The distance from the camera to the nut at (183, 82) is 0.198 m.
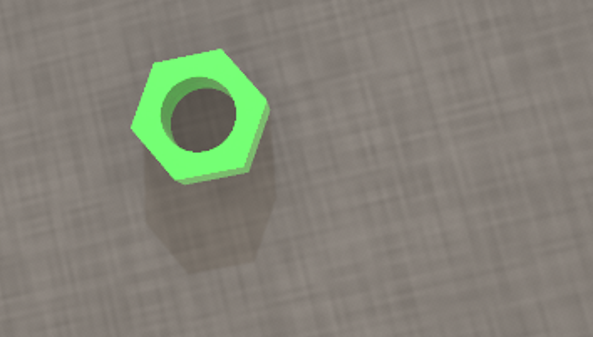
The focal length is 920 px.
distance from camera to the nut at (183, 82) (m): 0.198
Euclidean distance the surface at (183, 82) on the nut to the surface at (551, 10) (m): 0.082
